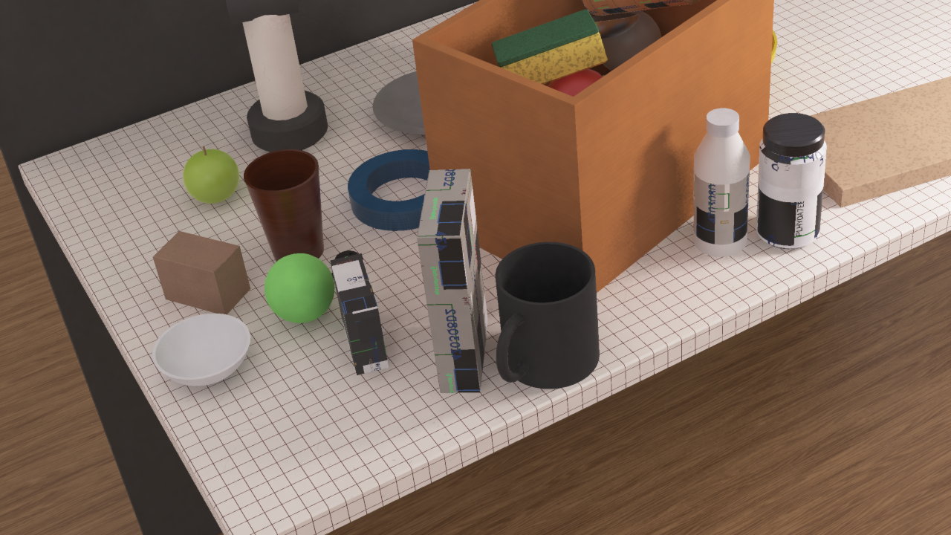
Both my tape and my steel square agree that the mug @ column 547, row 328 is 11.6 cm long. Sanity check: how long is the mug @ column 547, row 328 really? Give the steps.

Actual size = 11.6 cm, as given
There's nothing to calculate: the length is 11.6 cm.
